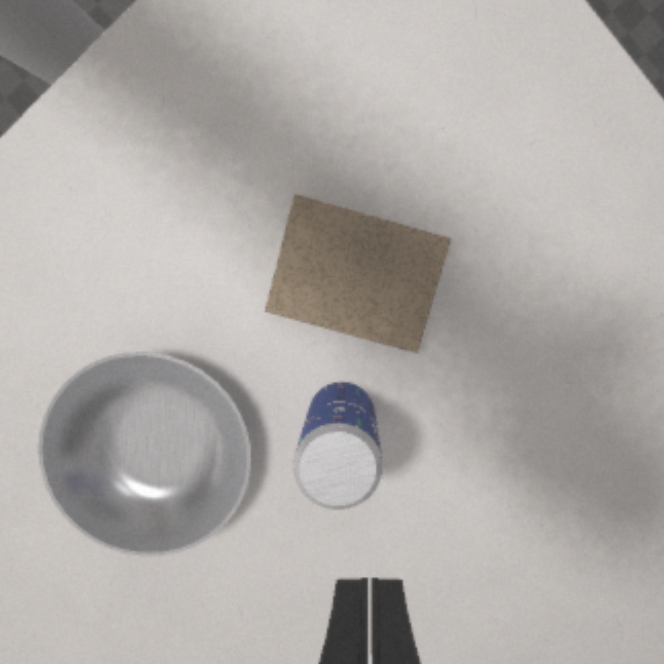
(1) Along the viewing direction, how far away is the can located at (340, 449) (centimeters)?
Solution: about 35.1 cm
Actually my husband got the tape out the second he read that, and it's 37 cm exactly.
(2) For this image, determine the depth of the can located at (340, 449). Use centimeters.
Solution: 37 cm
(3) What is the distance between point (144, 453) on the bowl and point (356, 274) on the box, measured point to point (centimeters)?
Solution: about 23.4 cm
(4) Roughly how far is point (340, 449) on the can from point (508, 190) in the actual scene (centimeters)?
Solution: about 25.8 cm
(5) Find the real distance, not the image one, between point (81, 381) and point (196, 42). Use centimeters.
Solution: about 27.7 cm
